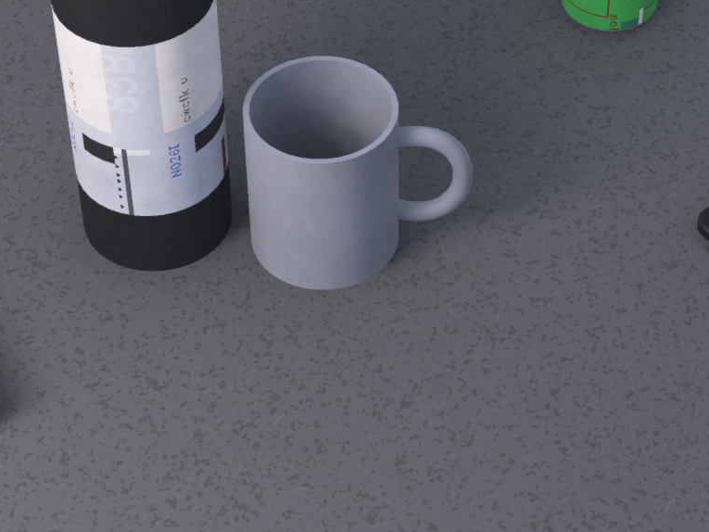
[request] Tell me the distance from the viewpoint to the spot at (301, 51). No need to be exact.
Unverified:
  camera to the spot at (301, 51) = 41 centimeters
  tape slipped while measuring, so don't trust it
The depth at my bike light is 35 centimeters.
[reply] about 127 centimeters
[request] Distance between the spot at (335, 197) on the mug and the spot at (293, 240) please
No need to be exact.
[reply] about 4 centimeters
